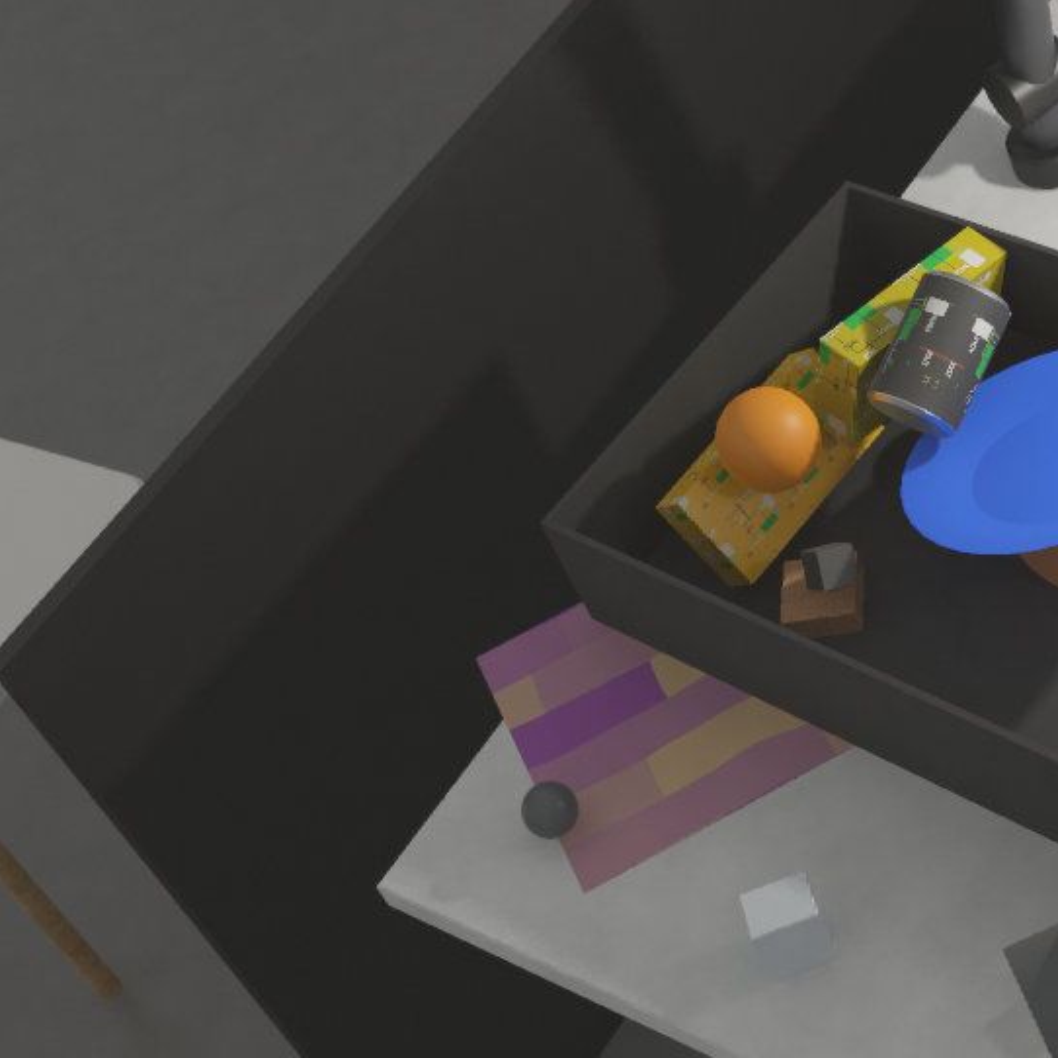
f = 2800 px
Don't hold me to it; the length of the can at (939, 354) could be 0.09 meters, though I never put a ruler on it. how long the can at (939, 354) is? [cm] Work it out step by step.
Distance ≈ 210.3 cm
Endpoints: (906, 425), (972, 282)
Apparent span = √((972 - 906)² + (425 - 282)²) = 157 px
Actual span = distance × apparent span / focal length = 210.3 × 157 / 2800 = 11.8 cm
